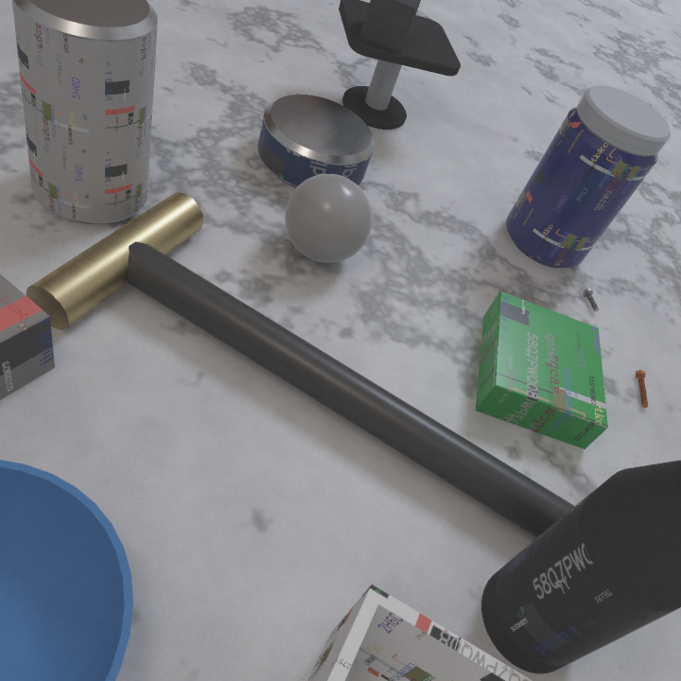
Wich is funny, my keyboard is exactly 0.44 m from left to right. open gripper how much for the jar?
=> About 0.068 m across.
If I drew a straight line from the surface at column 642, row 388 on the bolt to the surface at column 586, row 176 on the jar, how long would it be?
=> It's about 0.152 m.
